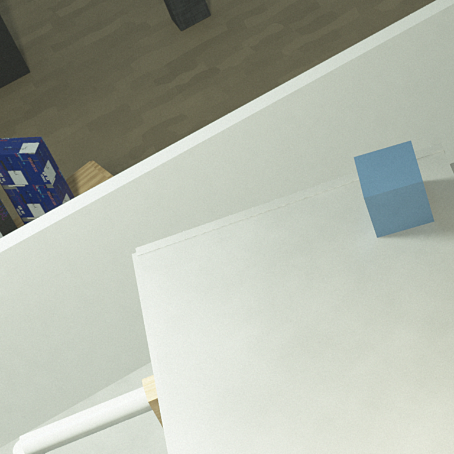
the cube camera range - 37.3 inches
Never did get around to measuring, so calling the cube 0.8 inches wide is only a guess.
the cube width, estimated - 1.6 inches
